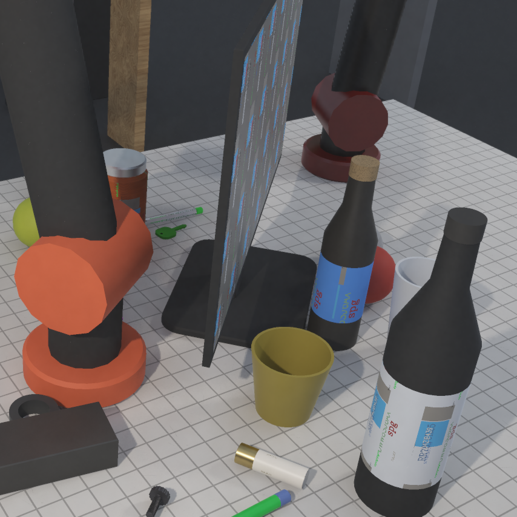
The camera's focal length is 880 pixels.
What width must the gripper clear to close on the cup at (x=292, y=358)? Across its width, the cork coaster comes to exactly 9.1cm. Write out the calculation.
Distance from the camera ≈ 89.1 cm
Opposite edges: (253, 377), (326, 377)
Span in pixels = 326 - 253 = 73 px
Physical span = distance from the camera * span in pixels / focal length = 89.1 * 73 / 880 = 7.4 cm
